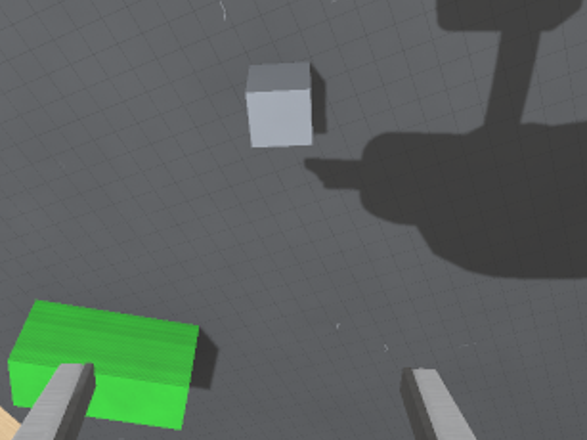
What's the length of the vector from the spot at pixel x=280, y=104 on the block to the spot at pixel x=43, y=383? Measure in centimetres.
It's about 23.6 centimetres.
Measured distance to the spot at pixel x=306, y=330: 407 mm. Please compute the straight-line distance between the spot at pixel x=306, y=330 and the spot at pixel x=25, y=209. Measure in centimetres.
19.4 centimetres
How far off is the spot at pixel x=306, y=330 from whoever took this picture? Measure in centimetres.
That's 40.7 centimetres.
